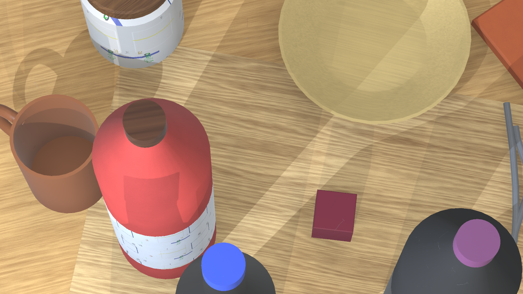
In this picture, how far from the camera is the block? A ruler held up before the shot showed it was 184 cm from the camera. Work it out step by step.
Distance from the camera ≈ 184.0 cm (as stated)
Answer: 184.0 cm
